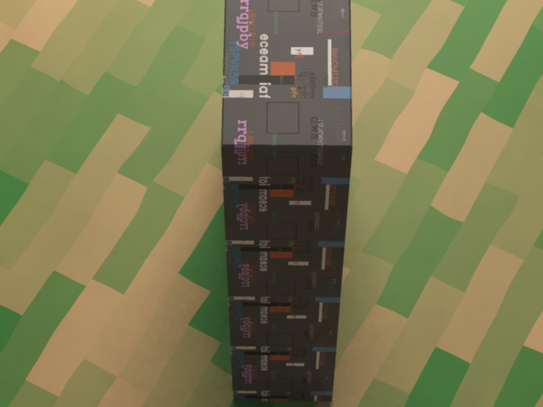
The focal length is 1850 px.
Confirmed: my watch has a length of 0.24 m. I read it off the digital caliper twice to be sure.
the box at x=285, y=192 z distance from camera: 0.81 m
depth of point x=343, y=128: 0.78 m
